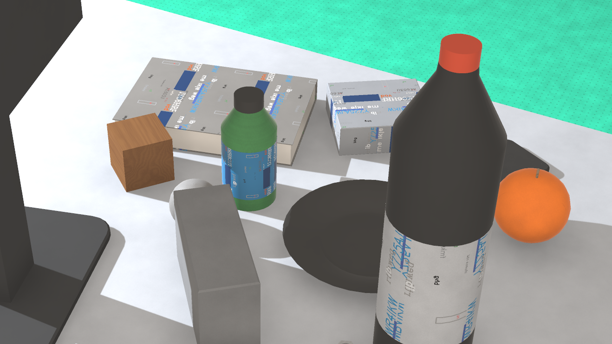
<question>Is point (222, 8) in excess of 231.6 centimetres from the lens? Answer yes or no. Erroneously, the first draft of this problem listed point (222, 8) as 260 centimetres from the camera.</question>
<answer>yes</answer>
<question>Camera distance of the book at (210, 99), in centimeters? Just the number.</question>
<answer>121.3</answer>
